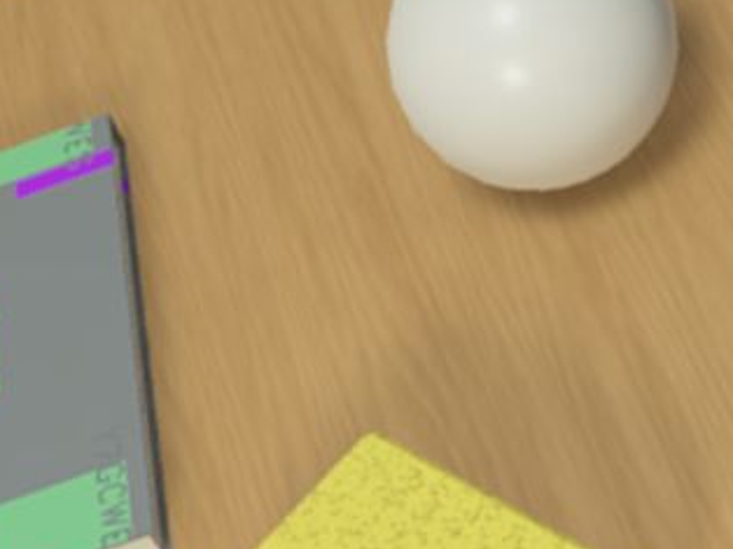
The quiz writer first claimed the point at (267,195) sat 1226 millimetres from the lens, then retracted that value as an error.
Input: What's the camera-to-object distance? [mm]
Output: 911
